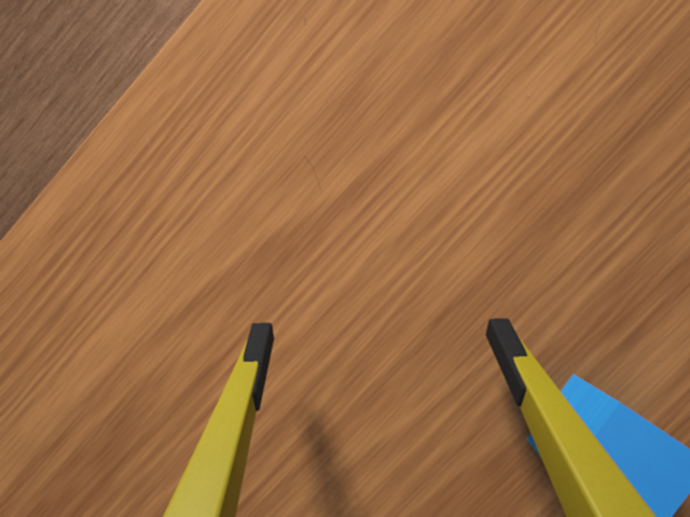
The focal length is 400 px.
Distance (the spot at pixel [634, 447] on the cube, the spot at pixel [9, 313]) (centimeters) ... 21
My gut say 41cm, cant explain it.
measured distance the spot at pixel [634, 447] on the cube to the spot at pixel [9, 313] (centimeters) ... 21
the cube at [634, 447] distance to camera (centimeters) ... 10
